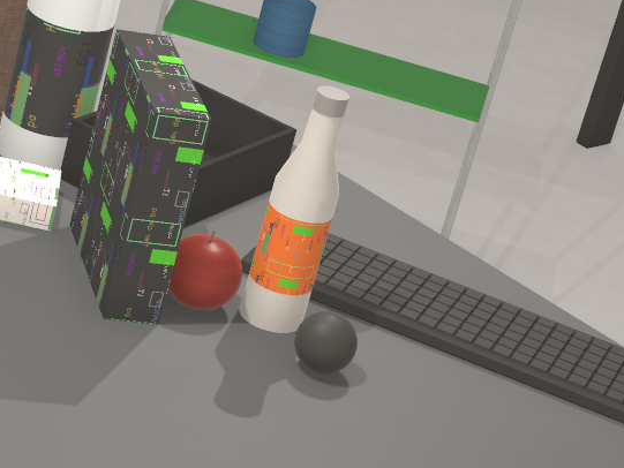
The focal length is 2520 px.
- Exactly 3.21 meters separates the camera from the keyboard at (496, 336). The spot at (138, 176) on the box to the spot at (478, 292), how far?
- 0.58 meters
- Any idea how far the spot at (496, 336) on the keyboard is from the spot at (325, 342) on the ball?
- 0.3 meters
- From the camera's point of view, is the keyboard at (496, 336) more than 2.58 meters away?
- yes
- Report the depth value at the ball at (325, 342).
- 3 meters
